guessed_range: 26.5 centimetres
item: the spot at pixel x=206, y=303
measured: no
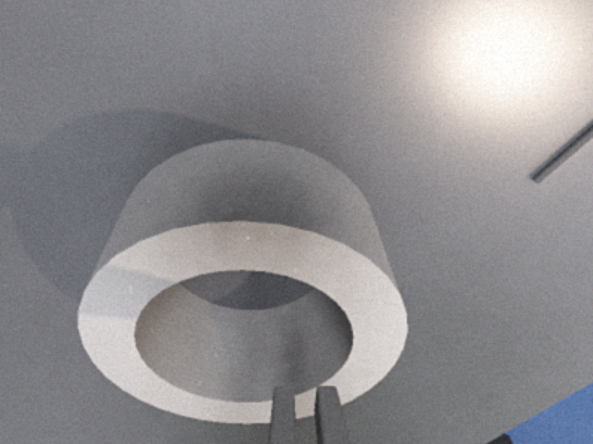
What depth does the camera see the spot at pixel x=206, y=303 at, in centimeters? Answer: 19.4
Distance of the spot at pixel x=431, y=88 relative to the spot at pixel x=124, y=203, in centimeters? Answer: 12.1
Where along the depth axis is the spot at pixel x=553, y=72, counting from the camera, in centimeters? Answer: 13.7
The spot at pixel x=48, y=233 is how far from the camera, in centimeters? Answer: 16.4
